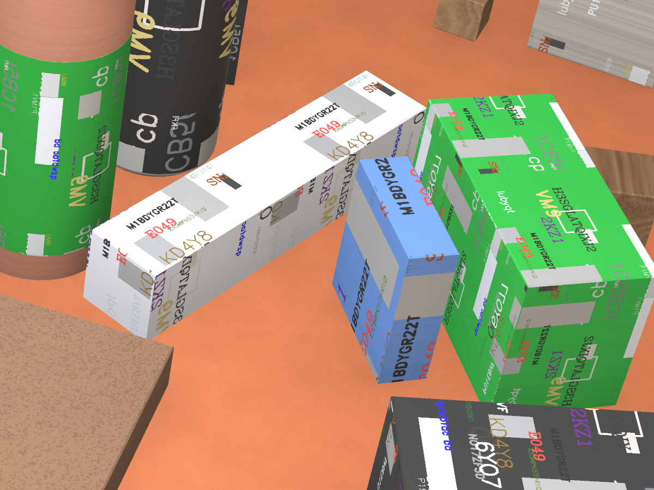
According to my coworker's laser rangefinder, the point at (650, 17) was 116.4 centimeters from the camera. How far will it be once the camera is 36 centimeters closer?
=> 80.4 centimeters
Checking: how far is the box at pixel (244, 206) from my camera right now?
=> about 97.5 centimeters
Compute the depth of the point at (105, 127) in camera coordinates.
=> about 93.4 centimeters
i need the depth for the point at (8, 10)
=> about 88.1 centimeters
